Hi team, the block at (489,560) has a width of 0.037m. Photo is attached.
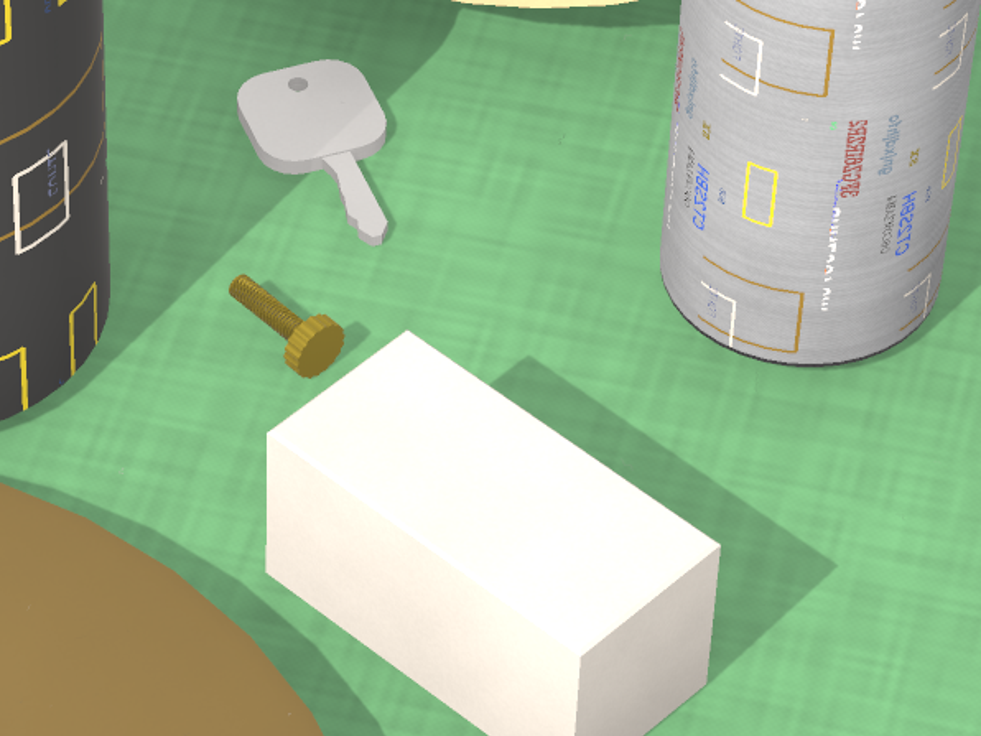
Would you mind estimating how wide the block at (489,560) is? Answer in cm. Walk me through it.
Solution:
Physical size ≈ 3.7 cm (your figure)
Answer: 3.7 cm
